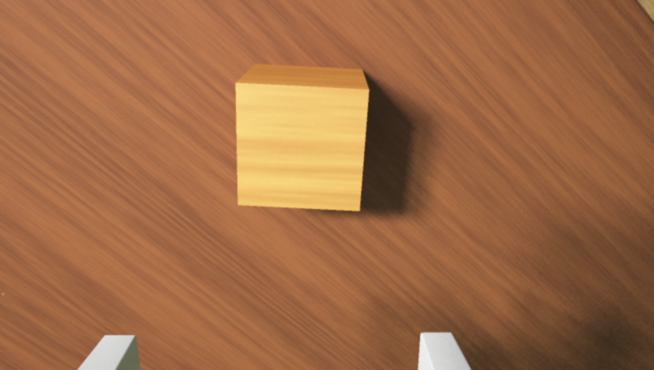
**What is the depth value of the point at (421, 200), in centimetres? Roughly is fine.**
25 centimetres.

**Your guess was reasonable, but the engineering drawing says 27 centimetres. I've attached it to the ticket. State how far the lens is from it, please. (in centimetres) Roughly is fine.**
27 centimetres.

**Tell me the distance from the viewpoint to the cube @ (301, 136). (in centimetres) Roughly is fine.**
20 centimetres.

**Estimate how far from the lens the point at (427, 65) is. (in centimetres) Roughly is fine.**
24 centimetres.

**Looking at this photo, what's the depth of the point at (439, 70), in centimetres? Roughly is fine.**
24 centimetres.

